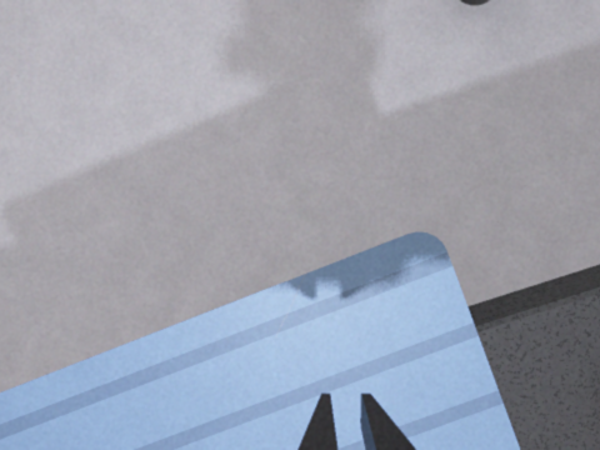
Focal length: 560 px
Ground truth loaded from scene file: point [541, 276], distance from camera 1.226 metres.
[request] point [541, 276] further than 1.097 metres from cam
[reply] yes
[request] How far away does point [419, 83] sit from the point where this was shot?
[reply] 1.159 metres
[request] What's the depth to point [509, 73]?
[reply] 1.157 metres
